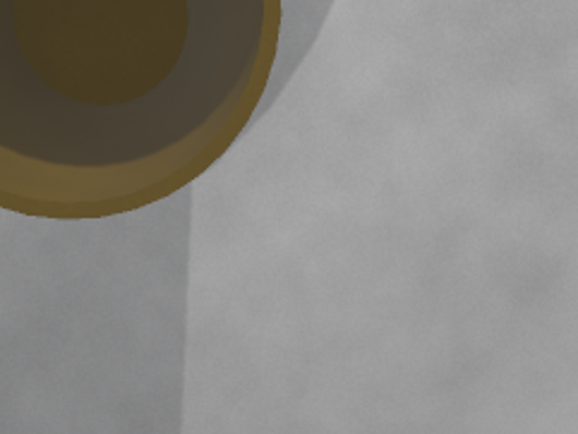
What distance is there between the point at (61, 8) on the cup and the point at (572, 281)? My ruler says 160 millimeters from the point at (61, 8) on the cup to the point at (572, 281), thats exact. 160 millimeters
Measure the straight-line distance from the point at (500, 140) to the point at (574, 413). around 86 millimeters
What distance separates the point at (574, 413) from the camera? around 288 millimeters
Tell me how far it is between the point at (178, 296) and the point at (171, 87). around 62 millimeters
